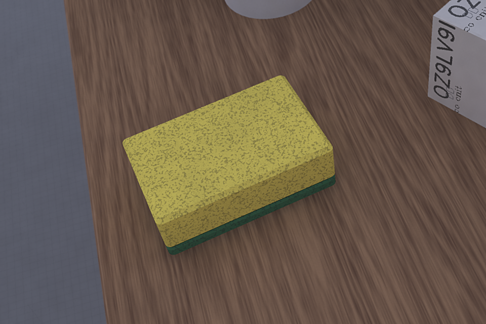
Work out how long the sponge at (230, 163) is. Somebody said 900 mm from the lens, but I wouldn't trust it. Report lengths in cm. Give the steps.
Distance from the camera: about 33.1 cm
Edge pixels: (145, 198), (316, 123)
Apparent span = sqrt((316 - 145)^2 + (198 - 123)^2) = 187 px
Focal length: about 730 px
Physical span = distance from the camera * apparent span / focal length = 33.1 * 187 / 730 = 8.5 cm
